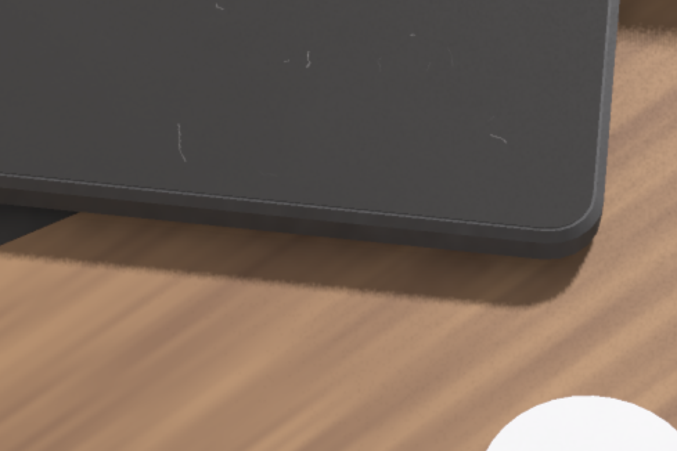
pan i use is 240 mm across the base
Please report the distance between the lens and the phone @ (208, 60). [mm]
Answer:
591
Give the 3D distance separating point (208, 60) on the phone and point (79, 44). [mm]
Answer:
23
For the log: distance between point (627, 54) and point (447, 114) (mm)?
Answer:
40
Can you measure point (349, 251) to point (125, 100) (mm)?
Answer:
48
